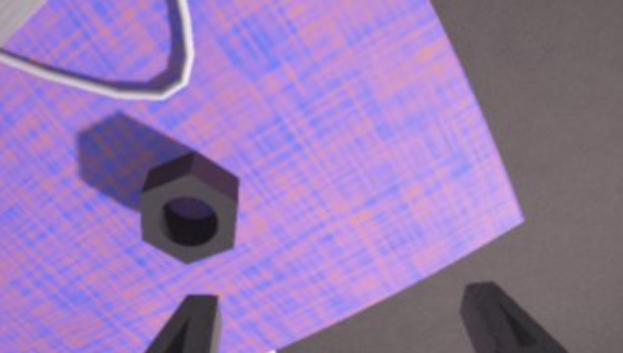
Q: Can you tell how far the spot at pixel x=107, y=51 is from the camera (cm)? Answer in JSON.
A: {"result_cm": 17.2}
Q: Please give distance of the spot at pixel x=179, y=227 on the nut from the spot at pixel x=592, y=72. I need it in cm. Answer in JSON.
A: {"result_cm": 104.8}
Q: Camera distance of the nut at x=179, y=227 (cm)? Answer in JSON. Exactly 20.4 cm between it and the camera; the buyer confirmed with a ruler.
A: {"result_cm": 20.4}
